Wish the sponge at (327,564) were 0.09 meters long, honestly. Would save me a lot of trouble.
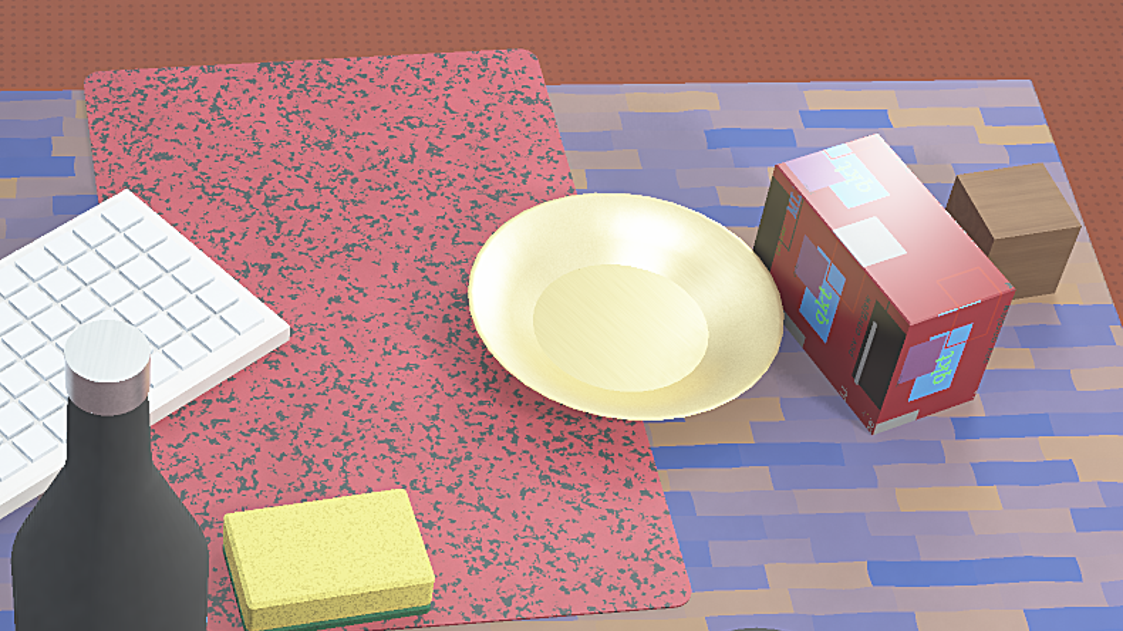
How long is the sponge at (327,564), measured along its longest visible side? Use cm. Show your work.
Distance from the camera ≈ 118.1 cm
Endpoints: (231, 578), (423, 548)
Size in pixels = √((423 − 231)² + (578 − 548)²) = 194 px
Focal length ≈ 2550 px
Real size = distance from the camera × size in pixels / focal length = 118.1 × 194 / 2550 = 9.0 cm
